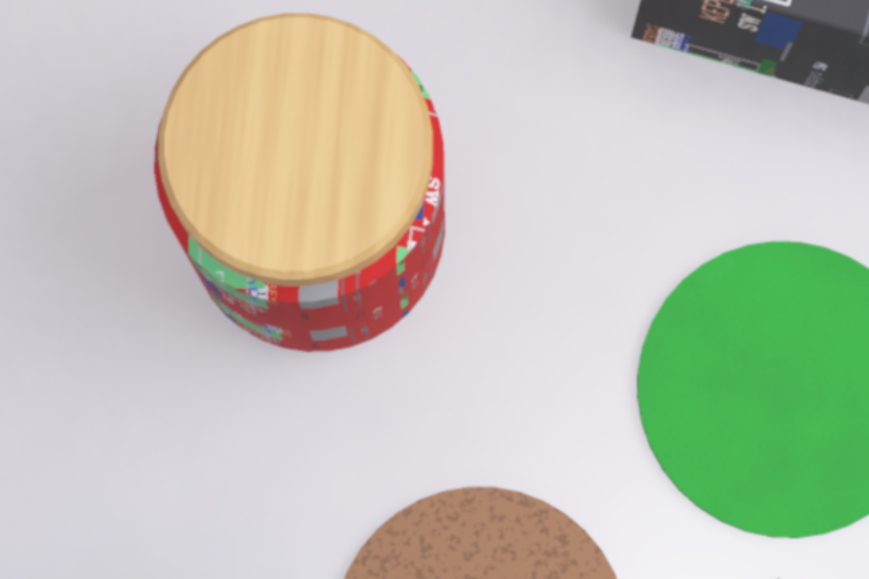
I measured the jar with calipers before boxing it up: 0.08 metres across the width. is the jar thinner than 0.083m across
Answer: yep
